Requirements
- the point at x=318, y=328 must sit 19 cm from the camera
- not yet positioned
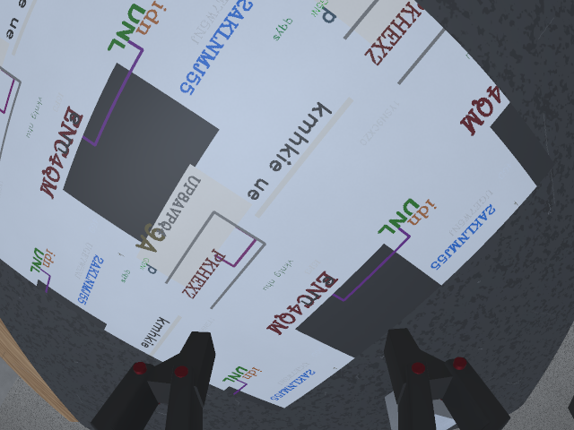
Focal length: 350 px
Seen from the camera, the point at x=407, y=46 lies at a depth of 10.4 cm.
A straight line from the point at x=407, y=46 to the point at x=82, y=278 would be 17.5 cm long.
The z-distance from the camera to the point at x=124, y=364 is 18.2 cm.
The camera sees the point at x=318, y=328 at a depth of 16.2 cm.
